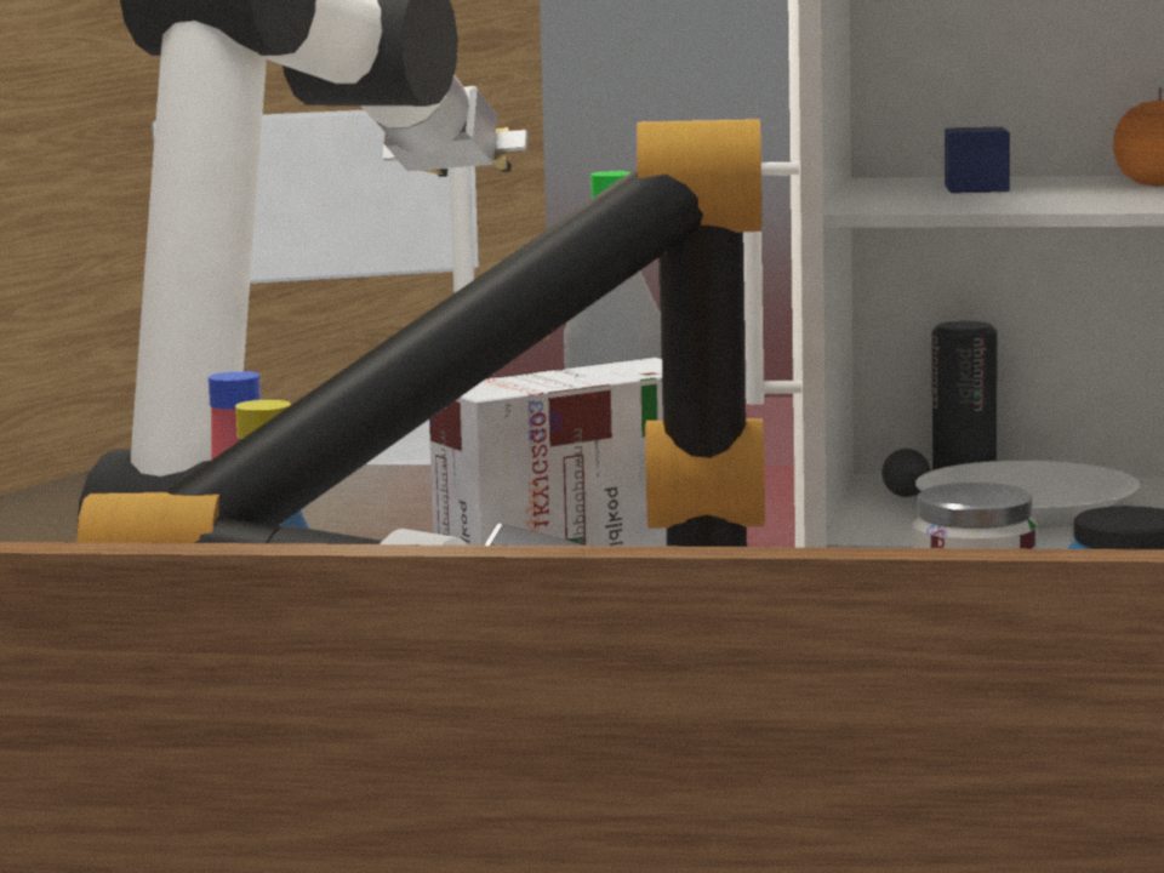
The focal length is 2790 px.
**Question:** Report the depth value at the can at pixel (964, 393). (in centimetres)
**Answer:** It's about 228 cm away.

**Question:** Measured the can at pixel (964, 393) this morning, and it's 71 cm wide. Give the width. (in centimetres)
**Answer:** Roughly 5 cm. The 71 cm figure must have the wrong number or unit.

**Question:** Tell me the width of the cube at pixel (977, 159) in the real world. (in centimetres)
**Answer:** 5 cm, roughly.

